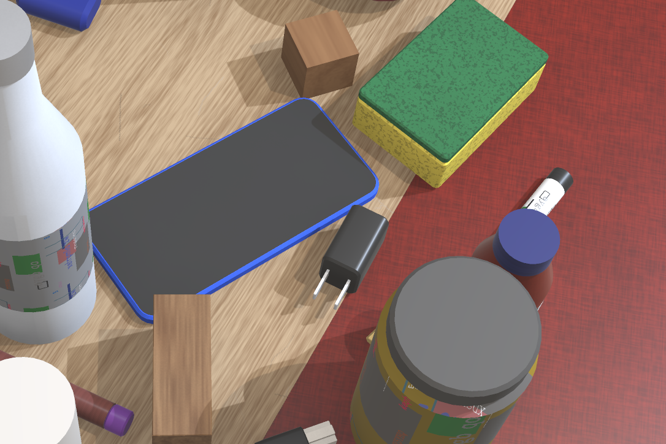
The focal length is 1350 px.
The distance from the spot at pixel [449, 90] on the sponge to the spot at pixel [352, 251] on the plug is 118 millimeters.
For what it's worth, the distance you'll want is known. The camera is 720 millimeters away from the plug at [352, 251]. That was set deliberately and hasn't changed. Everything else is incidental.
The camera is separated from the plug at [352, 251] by 720 millimeters.
